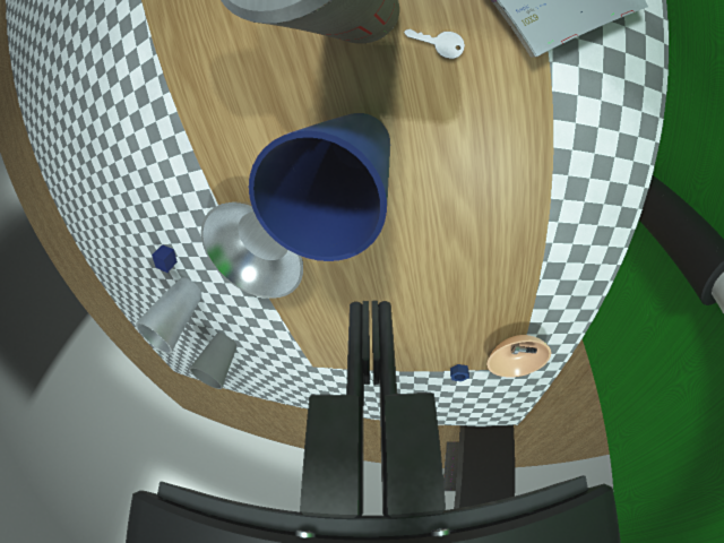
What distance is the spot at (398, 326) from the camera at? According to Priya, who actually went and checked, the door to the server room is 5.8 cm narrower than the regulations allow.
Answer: About 34.7 cm
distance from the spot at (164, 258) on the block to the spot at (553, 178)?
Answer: About 45.1 cm
